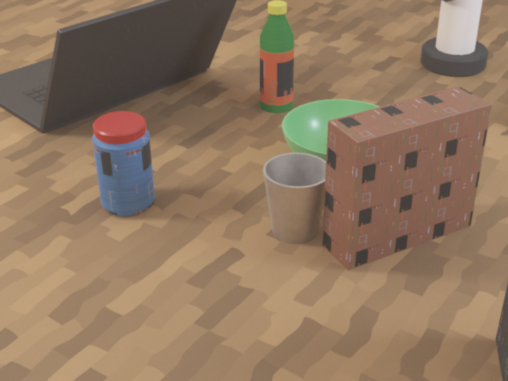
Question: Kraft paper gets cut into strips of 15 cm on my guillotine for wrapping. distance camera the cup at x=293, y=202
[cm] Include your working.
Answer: Real size ~ 11.8 cm
Opposite edges: (294, 153), (294, 244)
Size in the image = 244 - 153 = 91 px
Focal length ~ 780 px
Depth = focal length * real size / size in the image = 780 * 11.8 / 91 = 101.1 cm
